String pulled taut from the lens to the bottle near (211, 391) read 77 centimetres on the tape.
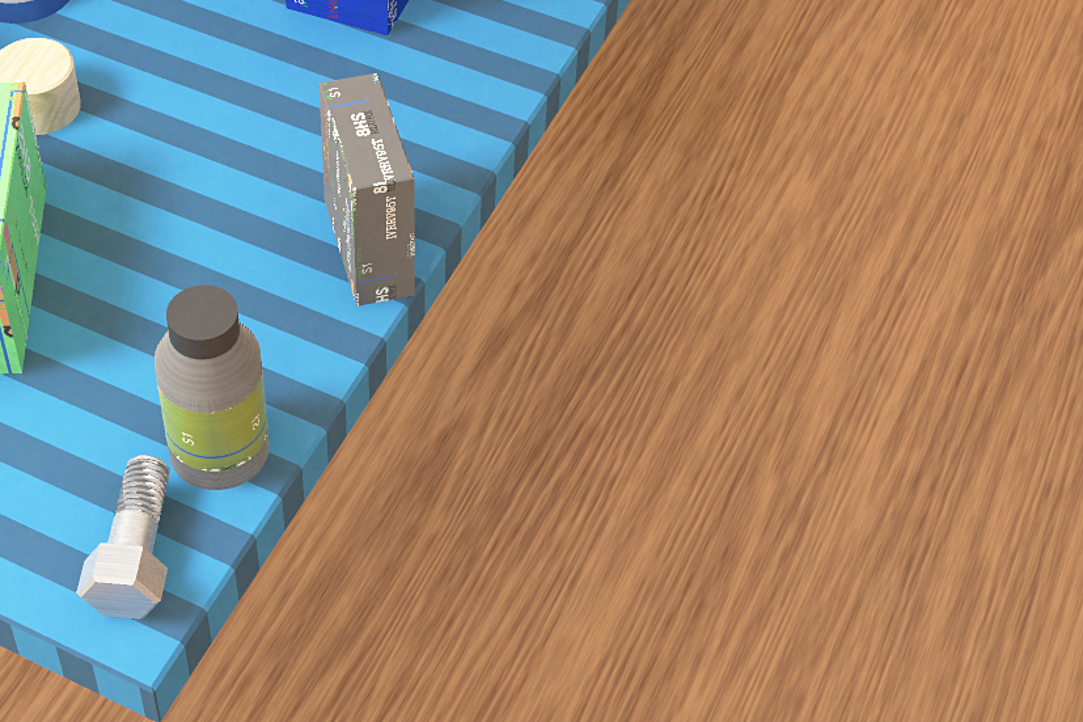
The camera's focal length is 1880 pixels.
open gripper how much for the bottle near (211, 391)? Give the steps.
Depth = 77.0 cm (given)
Edge pixels: (159, 393), (262, 381)
Size in pixels = sqrt((262 - 159)^2 + (393 - 381)^2) = 104 px
Real size = depth * size in pixels / focal length = 77.0 * 104 / 1880 = 4.3 cm
